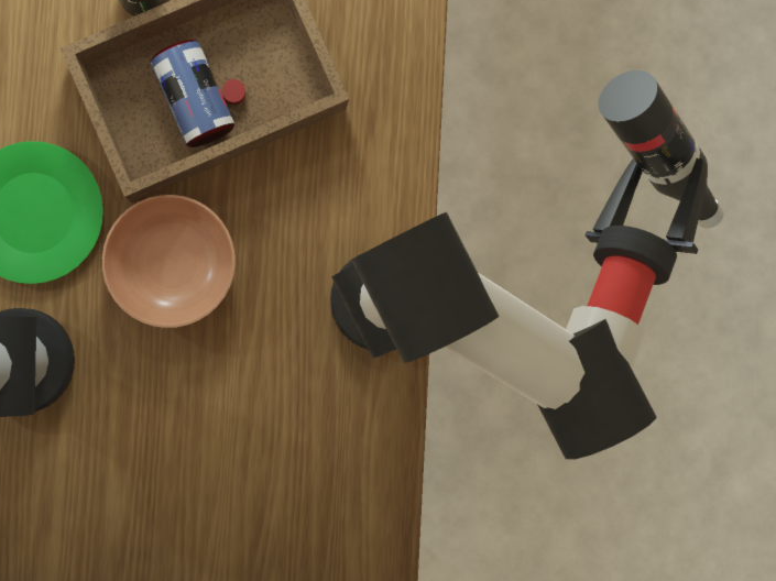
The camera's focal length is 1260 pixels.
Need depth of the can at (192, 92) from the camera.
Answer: Approximately 1.55 metres.
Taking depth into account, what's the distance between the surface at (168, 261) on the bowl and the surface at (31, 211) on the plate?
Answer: Approximately 0.19 metres.
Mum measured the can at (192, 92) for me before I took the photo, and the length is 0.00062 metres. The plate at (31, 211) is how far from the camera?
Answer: Approximately 1.61 metres.
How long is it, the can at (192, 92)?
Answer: It looks closer to 0.13 metres, so I'd double-check that 0.00062 metres.
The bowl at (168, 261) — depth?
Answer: Approximately 1.6 metres.
